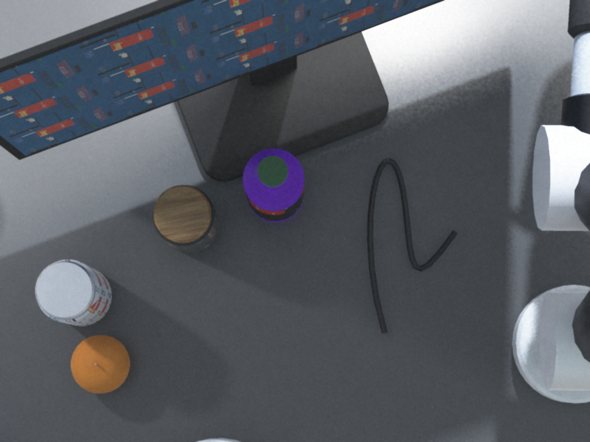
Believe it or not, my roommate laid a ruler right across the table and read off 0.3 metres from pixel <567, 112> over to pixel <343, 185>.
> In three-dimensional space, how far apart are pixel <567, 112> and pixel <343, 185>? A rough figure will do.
Straight line: 0.3 metres.
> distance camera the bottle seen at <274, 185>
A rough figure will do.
That's 1.2 metres.
